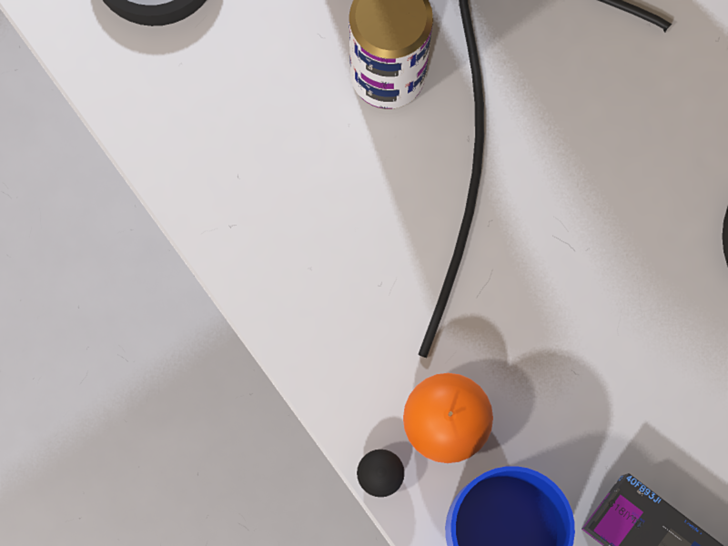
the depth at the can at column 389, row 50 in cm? 110.2cm.
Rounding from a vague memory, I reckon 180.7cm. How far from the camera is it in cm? 110.2cm.
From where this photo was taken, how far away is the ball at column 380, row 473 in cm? 116.1cm.
